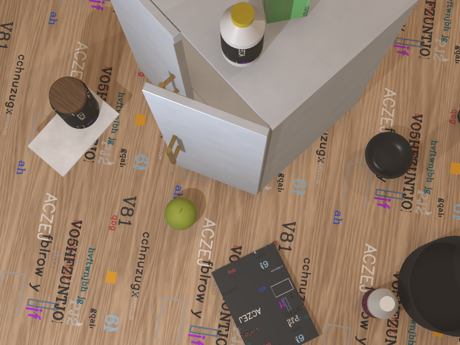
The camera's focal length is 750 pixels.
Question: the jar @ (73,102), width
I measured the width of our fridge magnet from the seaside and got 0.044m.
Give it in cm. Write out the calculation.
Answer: Distance from the camera ≈ 148.3 cm
Opposite edges: (60, 116), (88, 88)
Apparent size = sqrt((88 - 60)^2 + (116 - 88)^2) = 40 px
Real size = distance from the camera * apparent size / focal length = 148.3 * 40 / 750 = 7.9 cm
